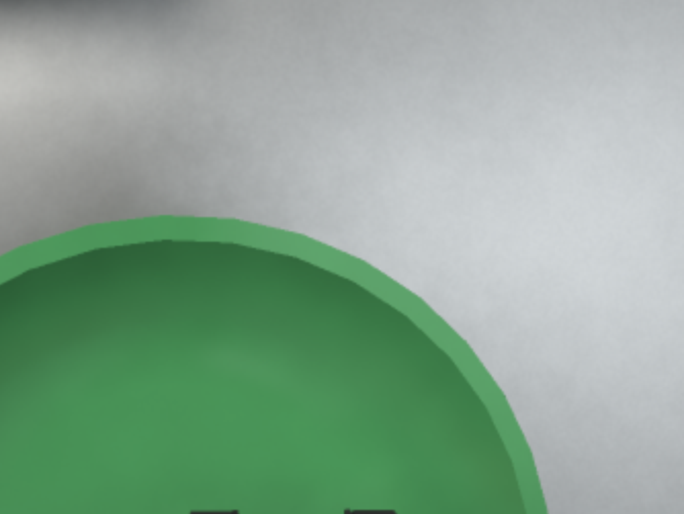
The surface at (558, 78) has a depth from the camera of 5 in.
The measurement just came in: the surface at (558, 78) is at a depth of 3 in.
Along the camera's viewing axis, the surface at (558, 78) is 3 in out.
